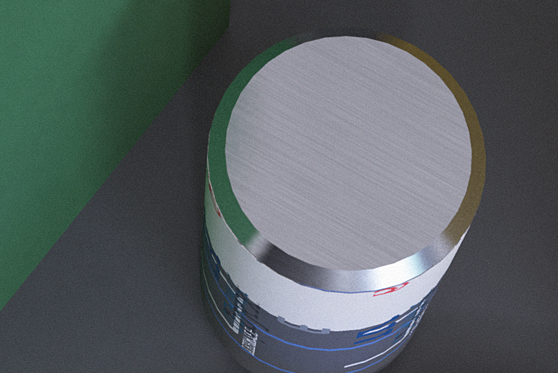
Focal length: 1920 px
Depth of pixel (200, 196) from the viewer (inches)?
Approx. 22.6 inches.
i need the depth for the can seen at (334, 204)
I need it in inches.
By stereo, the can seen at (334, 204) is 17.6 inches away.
17.6 inches.
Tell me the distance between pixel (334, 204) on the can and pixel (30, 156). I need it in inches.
Approx. 3.4 inches.
